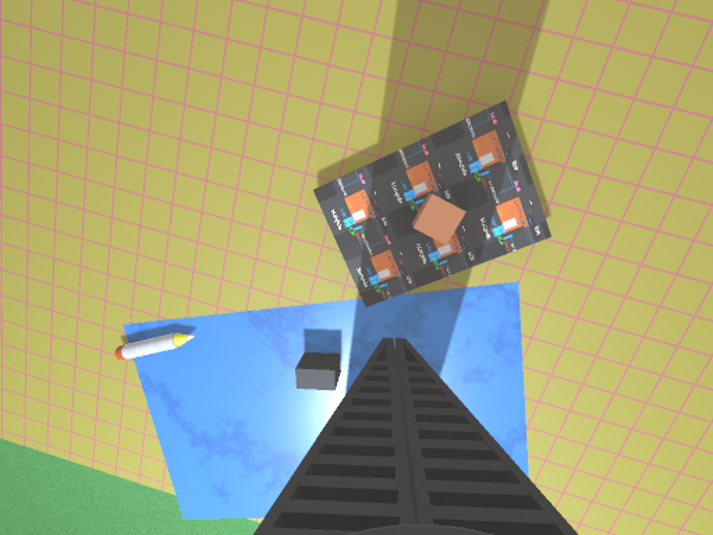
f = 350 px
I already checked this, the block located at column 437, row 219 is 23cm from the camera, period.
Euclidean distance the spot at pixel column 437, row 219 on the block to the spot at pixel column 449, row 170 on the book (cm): 4.1
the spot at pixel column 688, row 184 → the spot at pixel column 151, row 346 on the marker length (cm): 43.8
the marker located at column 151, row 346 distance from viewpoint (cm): 31
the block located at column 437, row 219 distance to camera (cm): 23
